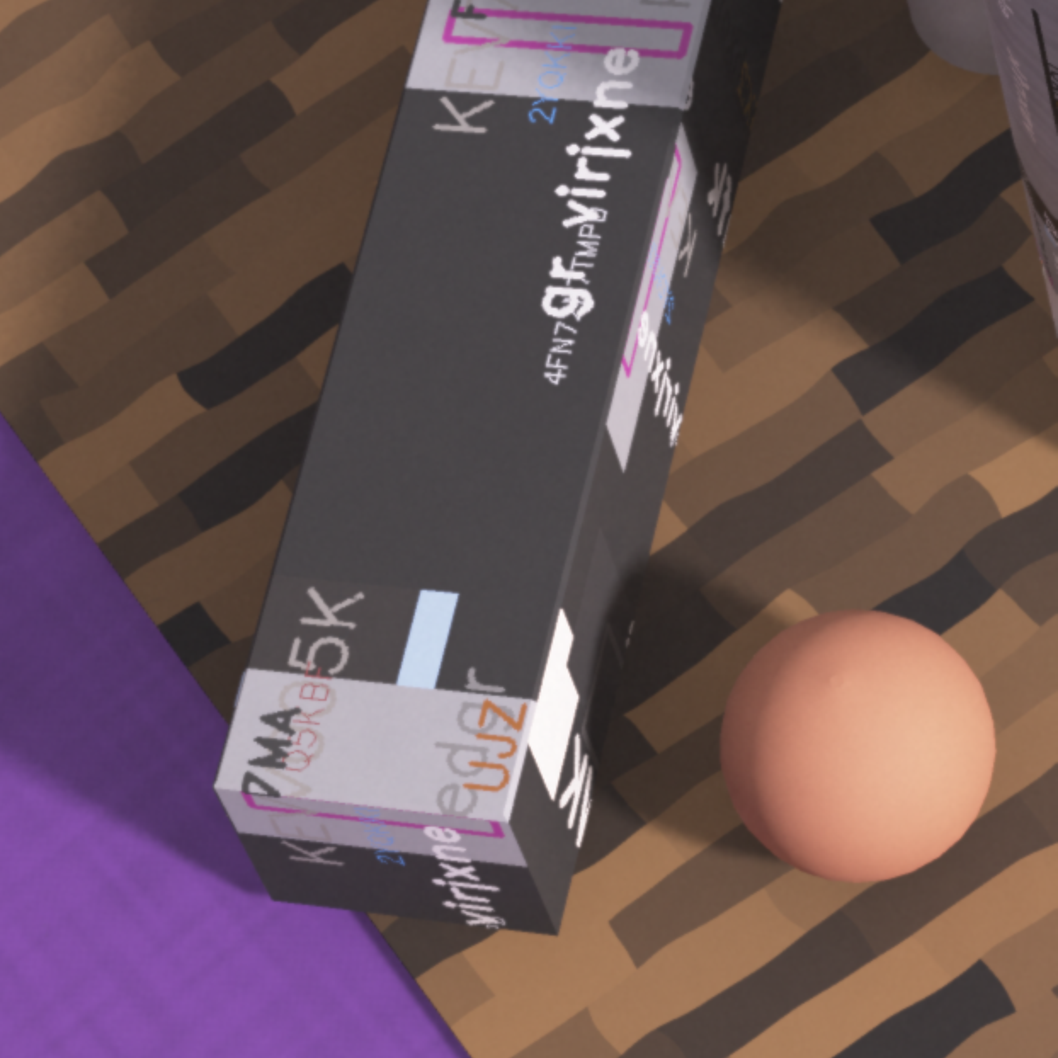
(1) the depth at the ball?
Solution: 79.3 cm
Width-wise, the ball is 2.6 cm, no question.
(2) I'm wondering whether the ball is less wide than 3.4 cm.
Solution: yes
